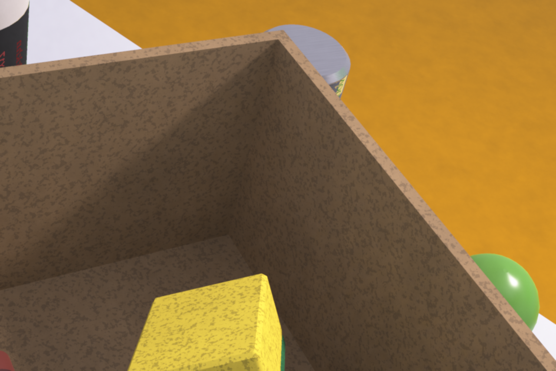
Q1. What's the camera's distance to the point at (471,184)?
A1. 219.4 cm.

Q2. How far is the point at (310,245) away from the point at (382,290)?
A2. 7.2 cm.

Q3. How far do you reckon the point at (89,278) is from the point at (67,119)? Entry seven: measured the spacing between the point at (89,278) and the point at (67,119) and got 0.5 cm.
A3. About 13.4 cm, going by the photo. Is 0.5 cm a typo?

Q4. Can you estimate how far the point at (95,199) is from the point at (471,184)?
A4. 169.8 cm.

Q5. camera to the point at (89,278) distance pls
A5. 62.4 cm.

